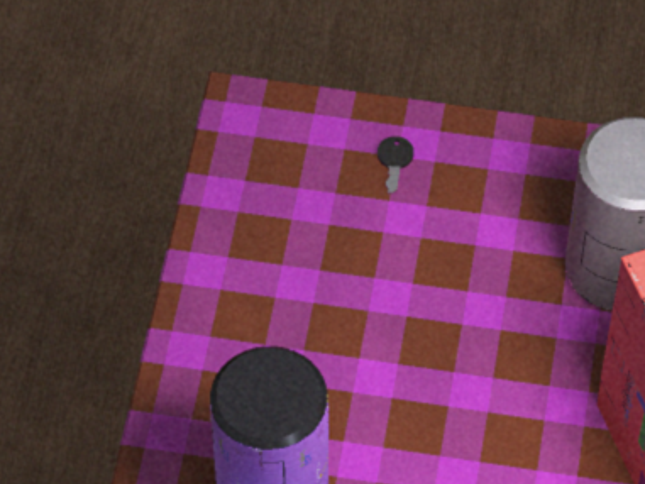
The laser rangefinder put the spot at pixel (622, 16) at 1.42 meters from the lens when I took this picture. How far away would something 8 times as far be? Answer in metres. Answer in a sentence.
It works out to 11.36 meters.
